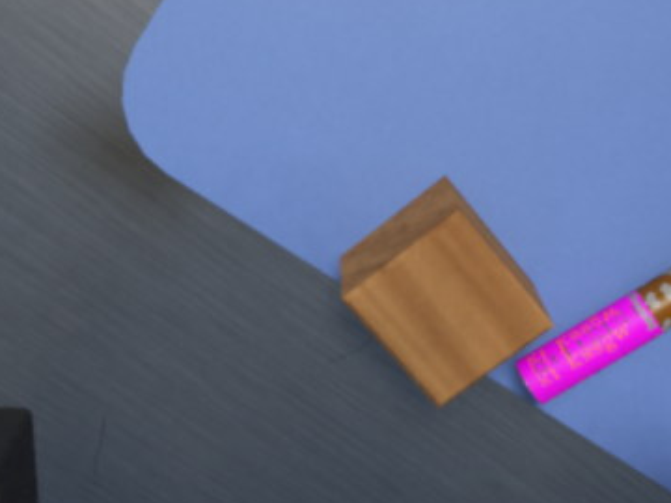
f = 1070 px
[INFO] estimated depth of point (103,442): 233 millimetres.
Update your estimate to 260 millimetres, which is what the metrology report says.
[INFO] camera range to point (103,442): 260 millimetres.
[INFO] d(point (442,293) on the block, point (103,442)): 97 millimetres.
